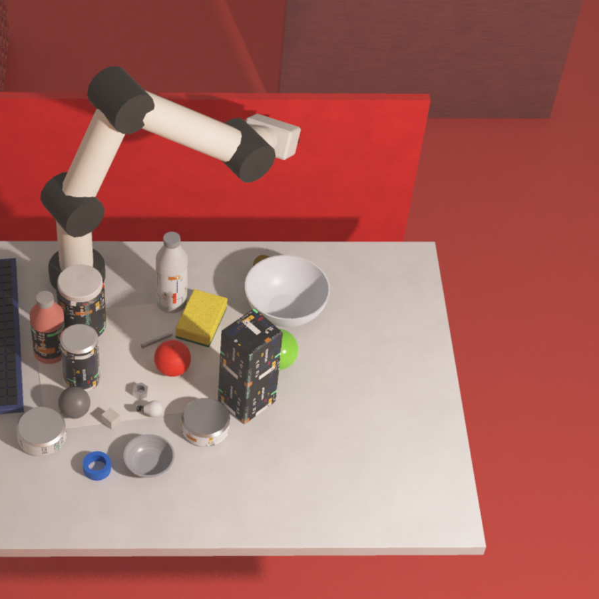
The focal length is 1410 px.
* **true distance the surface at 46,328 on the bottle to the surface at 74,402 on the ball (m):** 0.14
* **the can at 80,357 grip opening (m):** 0.06
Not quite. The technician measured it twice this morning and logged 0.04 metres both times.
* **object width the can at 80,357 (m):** 0.04
